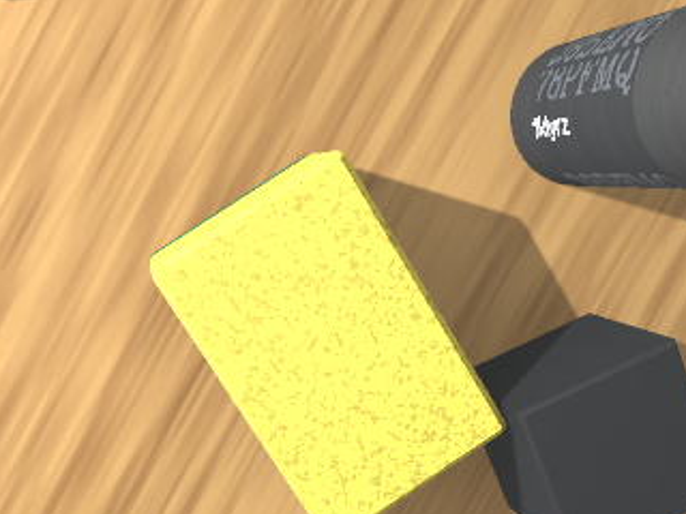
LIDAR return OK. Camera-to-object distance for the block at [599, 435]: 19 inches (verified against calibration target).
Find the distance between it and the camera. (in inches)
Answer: 19 inches
